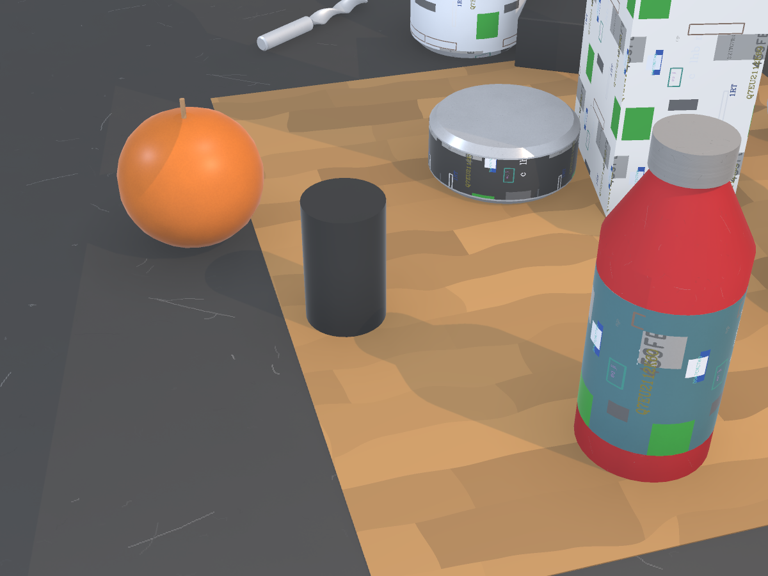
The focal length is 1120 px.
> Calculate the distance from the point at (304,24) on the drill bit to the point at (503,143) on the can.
25.5 cm
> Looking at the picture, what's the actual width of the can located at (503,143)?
8.3 cm
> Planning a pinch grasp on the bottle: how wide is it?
5.5 cm
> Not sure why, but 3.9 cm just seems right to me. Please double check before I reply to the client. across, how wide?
5.5 cm
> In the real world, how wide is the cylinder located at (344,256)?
3.8 cm
